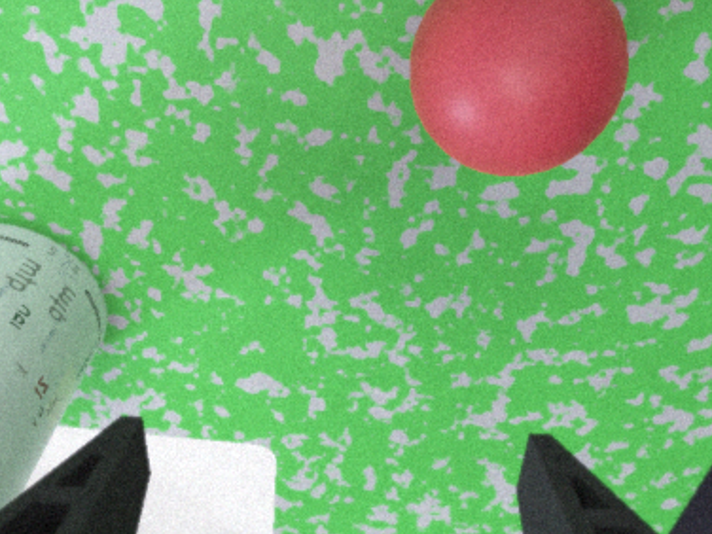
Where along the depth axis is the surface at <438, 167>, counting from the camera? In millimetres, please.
259 millimetres
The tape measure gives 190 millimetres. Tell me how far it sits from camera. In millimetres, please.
190 millimetres
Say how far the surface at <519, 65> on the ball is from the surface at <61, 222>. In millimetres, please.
136 millimetres
